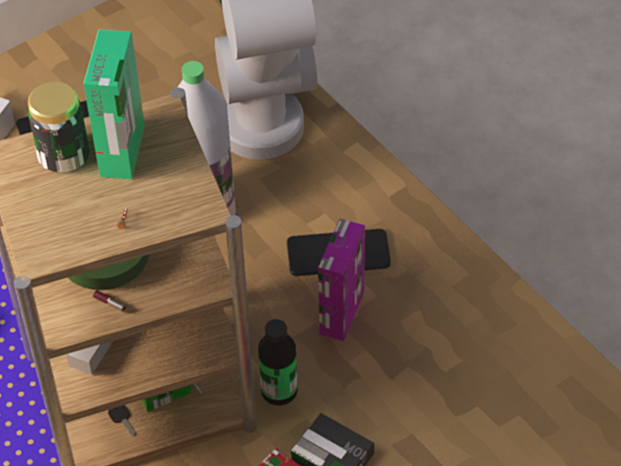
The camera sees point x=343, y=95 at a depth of 3.68 m.
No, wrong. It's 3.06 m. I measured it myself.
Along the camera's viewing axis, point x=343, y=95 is 3.06 m out.
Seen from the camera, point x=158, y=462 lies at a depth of 1.87 m.
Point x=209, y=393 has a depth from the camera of 1.92 m.
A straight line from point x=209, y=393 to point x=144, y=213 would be 0.37 m long.
